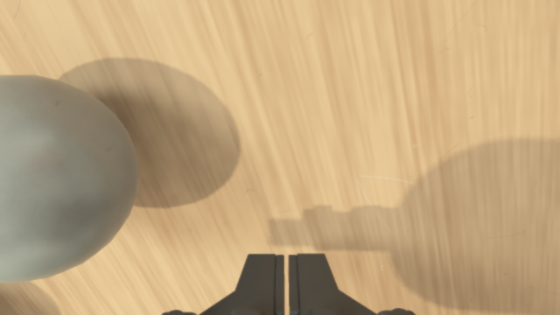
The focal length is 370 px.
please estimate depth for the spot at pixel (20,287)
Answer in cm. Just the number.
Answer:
13
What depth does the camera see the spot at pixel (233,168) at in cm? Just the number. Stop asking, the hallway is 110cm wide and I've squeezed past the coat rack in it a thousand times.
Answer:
11
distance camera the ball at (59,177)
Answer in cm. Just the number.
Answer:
7
